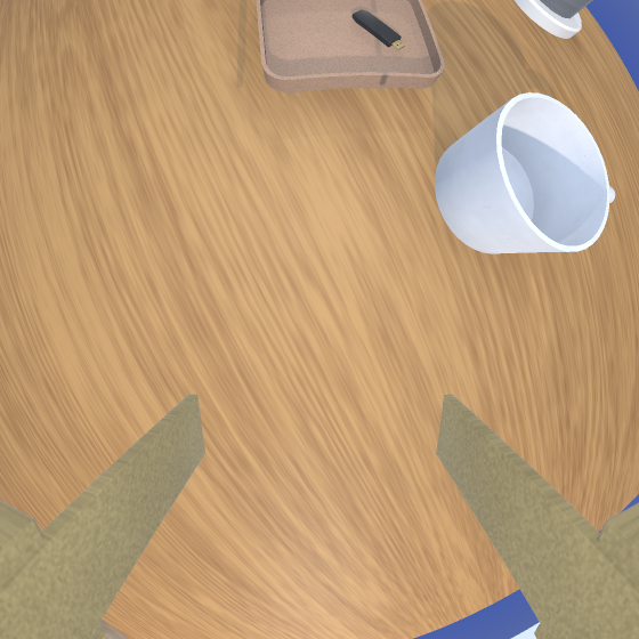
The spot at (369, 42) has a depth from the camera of 7 inches.
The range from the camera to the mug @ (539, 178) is 7 inches.
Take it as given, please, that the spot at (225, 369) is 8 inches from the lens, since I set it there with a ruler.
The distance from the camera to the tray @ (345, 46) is 7 inches.
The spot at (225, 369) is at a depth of 8 inches.
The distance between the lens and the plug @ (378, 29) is 6 inches.
